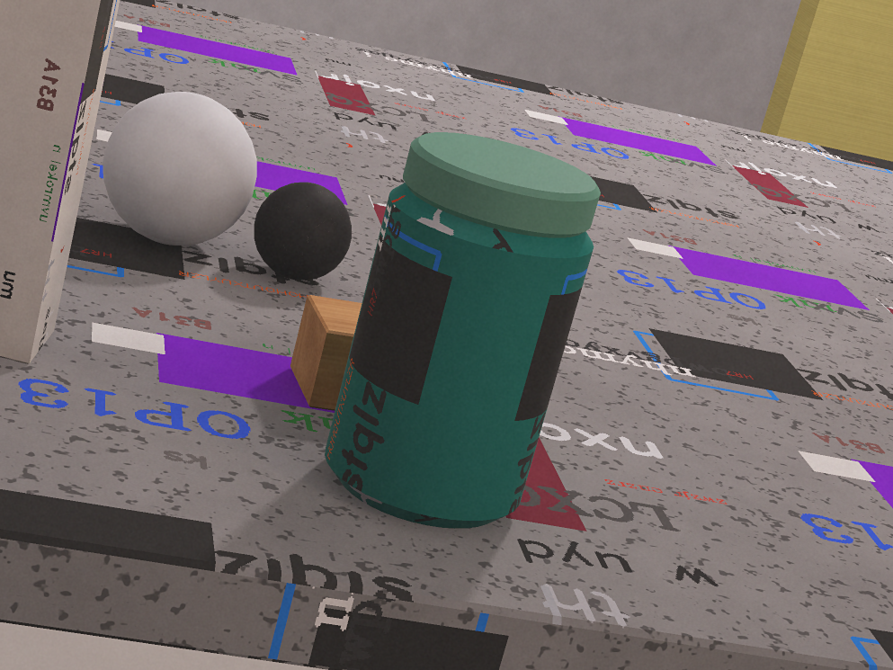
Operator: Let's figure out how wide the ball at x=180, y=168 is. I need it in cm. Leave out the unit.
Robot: 6.5
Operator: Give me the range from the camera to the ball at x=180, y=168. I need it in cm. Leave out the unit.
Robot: 82.6
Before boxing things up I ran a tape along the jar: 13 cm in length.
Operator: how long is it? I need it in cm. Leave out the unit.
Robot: 13
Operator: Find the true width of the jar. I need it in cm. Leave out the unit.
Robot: 6.8
